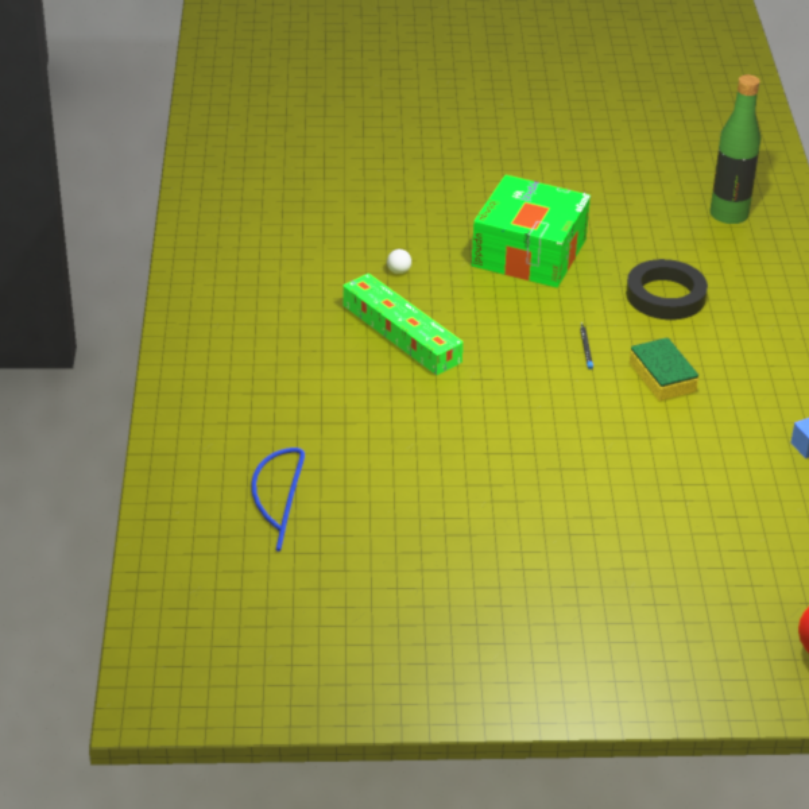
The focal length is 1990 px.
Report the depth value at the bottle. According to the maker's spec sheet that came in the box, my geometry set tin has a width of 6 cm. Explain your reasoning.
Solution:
True size ~ 5.9 cm
Edges: (718, 146), (758, 152)
Size in the image = sqrt((758 - 718)**2 + (152 - 146)**2) = 40 px
Distance from the camera = focal length * true size / size in the image = 1990 * 5.9 / 40 = 293.5 cm
